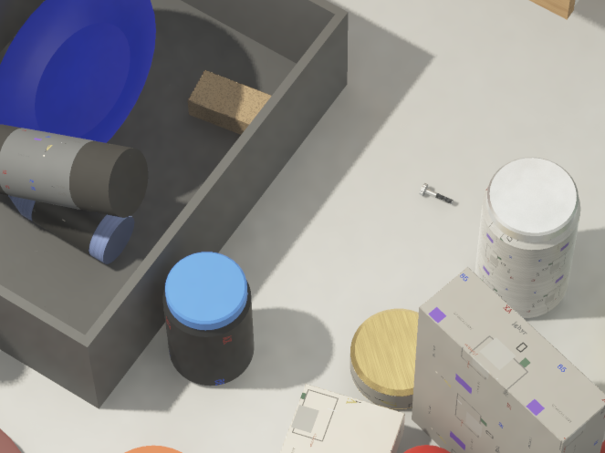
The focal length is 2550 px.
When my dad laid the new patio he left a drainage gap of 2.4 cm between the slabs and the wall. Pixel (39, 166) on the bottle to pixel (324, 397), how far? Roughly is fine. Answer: Around 31 cm
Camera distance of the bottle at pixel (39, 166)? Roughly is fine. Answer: Around 217 cm
